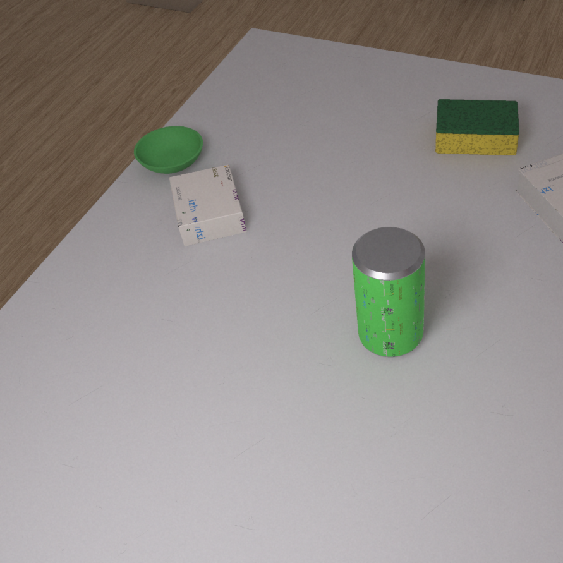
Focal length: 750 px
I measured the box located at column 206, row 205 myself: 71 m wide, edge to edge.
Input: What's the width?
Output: It looks closer to 71 millimetres, so I'd double-check that 71 m.
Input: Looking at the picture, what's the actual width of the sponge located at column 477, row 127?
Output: Just about 101 millimetres.
